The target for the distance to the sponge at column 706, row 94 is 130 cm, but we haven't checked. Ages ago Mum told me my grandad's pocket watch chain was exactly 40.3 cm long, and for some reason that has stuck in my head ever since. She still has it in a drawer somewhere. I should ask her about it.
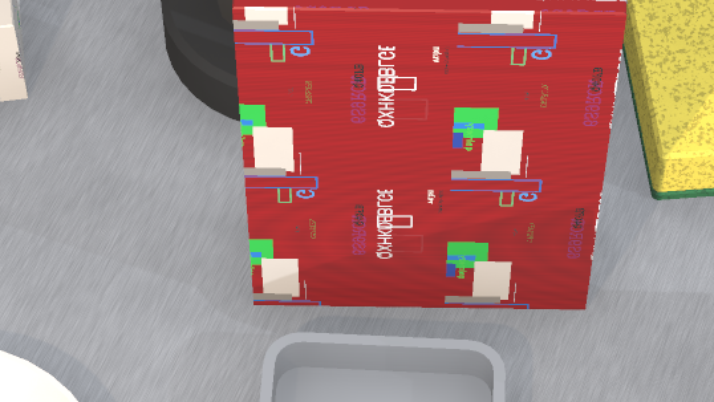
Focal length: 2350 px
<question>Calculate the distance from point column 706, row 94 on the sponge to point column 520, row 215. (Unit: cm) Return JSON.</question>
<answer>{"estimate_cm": 14.8}</answer>
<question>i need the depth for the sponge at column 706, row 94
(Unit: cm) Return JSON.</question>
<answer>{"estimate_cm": 116.6}</answer>
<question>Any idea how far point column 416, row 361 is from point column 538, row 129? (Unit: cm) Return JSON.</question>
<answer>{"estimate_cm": 14.4}</answer>
